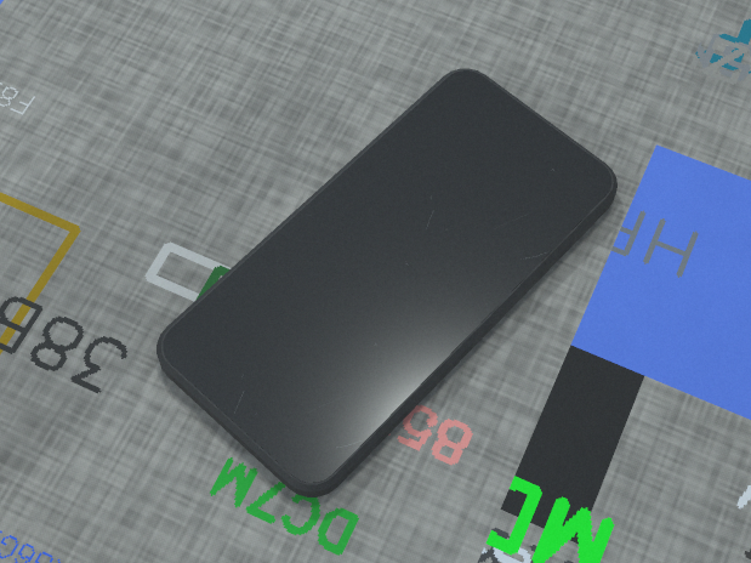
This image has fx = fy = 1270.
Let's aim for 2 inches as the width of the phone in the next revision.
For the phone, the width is 3 inches.
